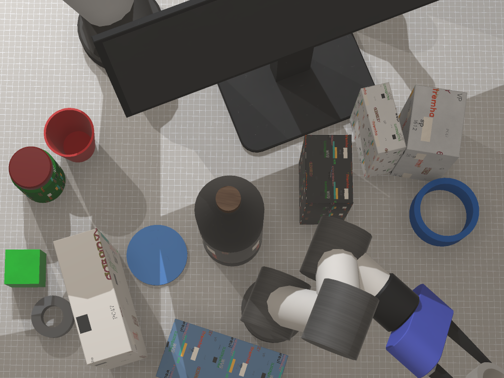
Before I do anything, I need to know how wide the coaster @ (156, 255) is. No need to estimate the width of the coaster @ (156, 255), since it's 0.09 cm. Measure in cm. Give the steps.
0.09 cm can't be right, so I'll go by the picture.
Distance ≈ 155.3 cm
Endpoints: (126, 255), (187, 255)
Apparent span = 187 - 126 = 61 px
Focal length ≈ 1060 px
True span = distance × apparent span / focal length = 155.3 × 61 / 1060 = 8.9 cm
